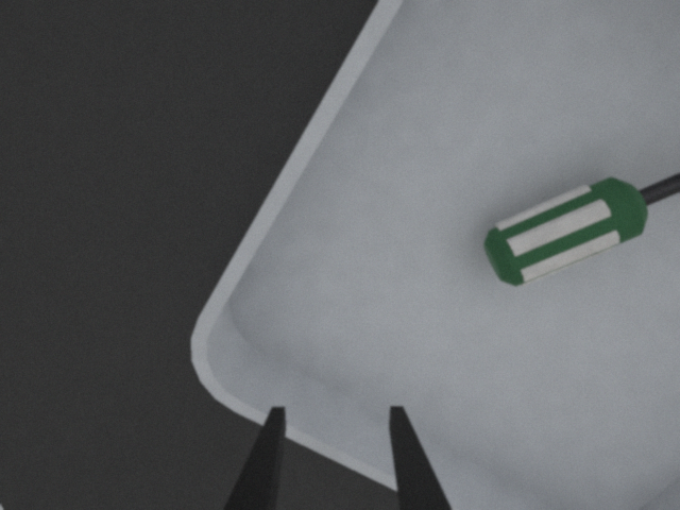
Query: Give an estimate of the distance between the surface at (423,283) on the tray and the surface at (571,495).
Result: 4.4 in
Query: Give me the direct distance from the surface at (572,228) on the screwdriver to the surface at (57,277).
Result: 6.3 in
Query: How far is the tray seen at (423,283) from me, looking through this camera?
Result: 5.6 in
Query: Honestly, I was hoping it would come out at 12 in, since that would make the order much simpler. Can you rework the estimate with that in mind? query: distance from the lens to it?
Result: 5.6 in
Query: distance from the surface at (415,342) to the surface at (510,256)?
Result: 1.9 in
